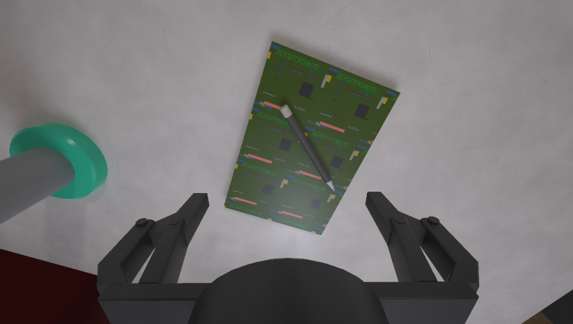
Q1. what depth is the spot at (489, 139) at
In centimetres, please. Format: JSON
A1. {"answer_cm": 25}

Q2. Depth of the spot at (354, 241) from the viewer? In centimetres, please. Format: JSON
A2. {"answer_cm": 31.5}

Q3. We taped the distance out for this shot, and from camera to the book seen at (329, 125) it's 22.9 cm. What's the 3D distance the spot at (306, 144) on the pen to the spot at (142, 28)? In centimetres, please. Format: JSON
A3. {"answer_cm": 18.5}

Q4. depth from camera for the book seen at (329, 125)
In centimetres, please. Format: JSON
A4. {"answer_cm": 22.9}

